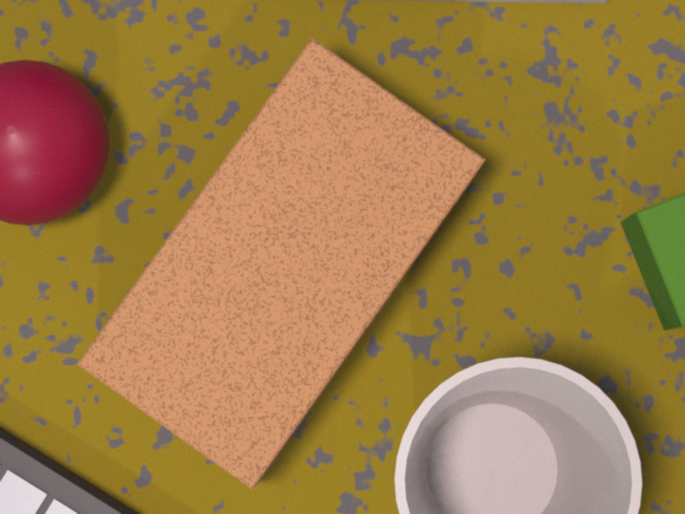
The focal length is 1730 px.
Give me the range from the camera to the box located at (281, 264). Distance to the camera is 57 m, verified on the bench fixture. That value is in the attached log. About 56.9 centimeters, going by the photo. Is 57 m a typo?
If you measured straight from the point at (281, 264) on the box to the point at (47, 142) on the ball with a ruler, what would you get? approx. 8.7 centimeters
